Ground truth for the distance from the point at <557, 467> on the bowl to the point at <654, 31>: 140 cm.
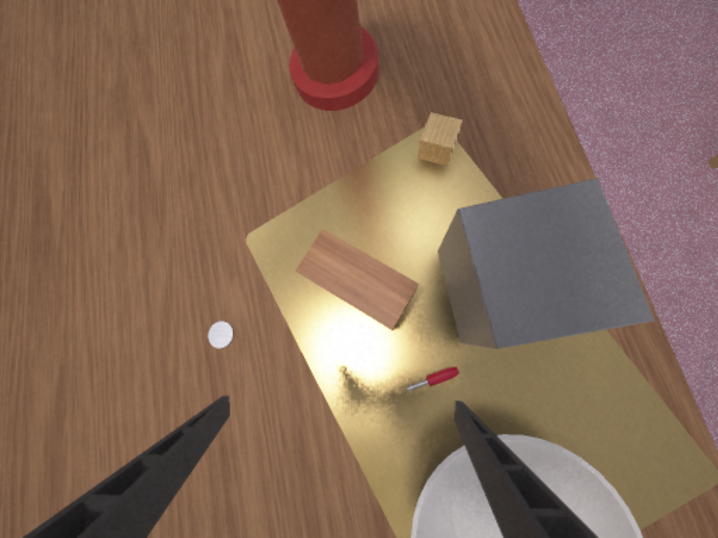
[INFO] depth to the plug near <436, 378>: 20.3 cm.
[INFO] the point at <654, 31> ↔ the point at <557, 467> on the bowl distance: 140 cm.
